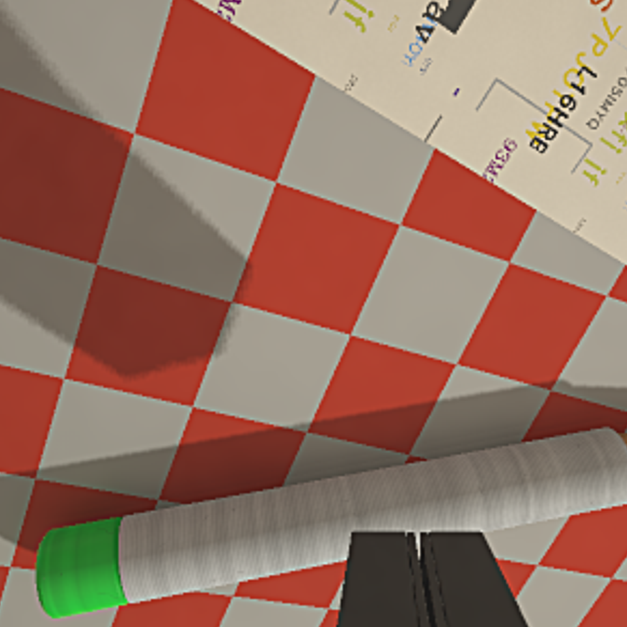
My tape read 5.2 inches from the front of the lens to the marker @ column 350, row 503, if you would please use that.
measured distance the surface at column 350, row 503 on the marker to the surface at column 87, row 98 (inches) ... 3.4
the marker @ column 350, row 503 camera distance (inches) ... 5.2
